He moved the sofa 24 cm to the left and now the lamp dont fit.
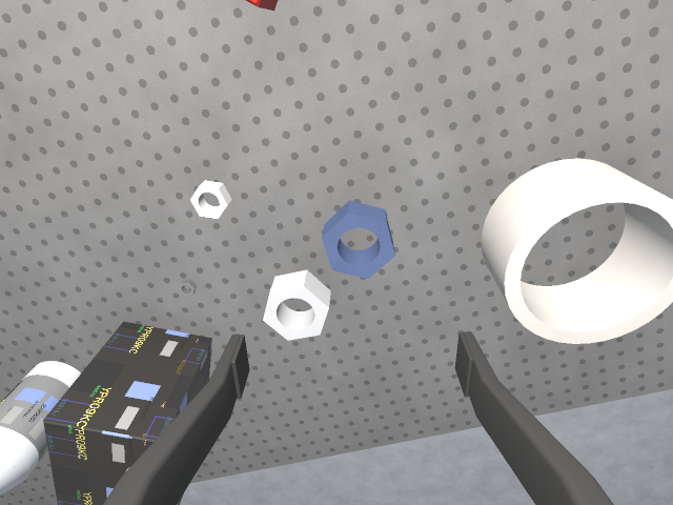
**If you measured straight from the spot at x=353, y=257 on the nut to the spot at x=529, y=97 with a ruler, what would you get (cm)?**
13 cm

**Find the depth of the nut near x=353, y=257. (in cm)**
26.3 cm

